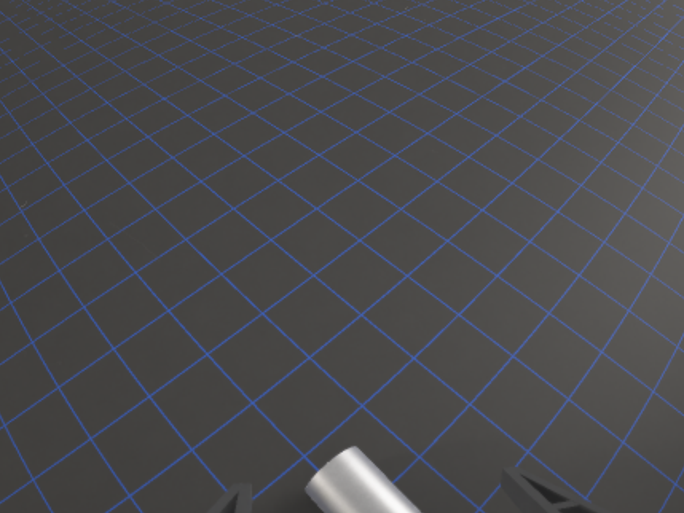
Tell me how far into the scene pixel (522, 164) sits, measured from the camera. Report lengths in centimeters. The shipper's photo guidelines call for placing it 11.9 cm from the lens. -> around 26.4 cm
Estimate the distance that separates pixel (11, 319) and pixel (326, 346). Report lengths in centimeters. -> around 13.5 cm
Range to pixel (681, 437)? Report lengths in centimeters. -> around 16.9 cm
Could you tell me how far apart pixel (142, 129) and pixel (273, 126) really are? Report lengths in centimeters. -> around 7.5 cm
